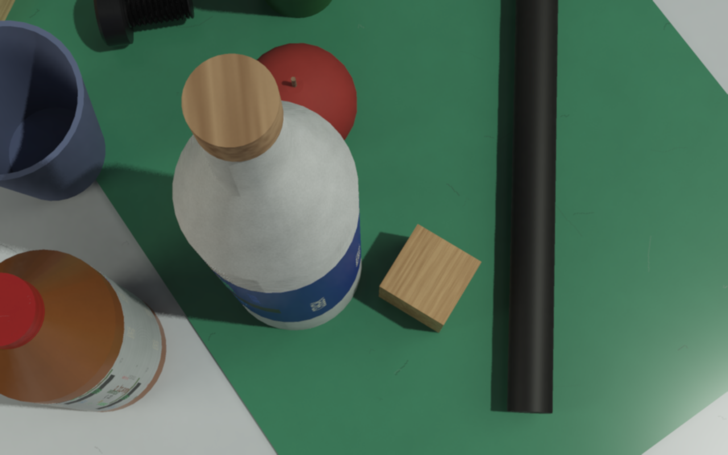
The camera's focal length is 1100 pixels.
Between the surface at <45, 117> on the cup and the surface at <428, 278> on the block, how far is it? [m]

0.246 m

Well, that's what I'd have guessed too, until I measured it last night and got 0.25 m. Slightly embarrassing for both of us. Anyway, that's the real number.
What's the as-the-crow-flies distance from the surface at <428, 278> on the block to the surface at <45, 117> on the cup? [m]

0.25 m

